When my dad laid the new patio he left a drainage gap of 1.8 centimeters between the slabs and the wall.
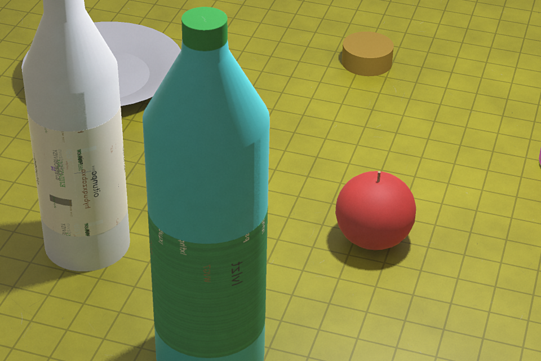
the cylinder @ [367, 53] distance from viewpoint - 129.2 centimeters
